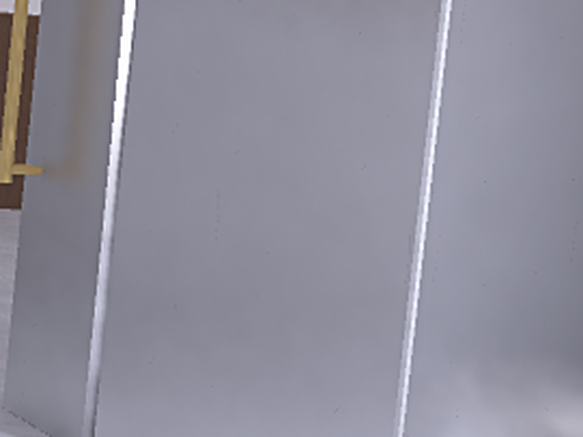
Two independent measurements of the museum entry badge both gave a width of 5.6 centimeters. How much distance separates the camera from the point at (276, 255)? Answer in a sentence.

The camera is 256 centimeters from the point at (276, 255).

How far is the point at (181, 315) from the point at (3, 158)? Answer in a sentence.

It comes to 22 centimeters.

